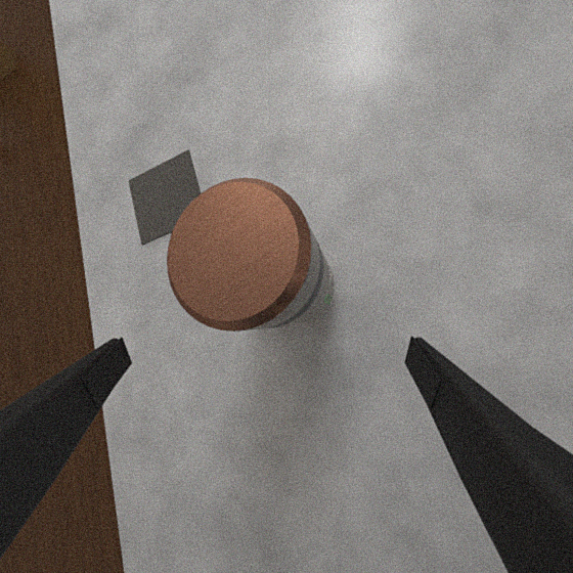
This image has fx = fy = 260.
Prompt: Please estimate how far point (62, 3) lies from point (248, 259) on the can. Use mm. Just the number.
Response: 531

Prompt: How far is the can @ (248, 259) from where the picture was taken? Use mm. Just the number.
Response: 105

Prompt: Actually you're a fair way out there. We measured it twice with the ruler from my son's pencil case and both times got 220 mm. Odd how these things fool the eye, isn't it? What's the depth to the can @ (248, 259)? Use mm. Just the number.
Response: 220

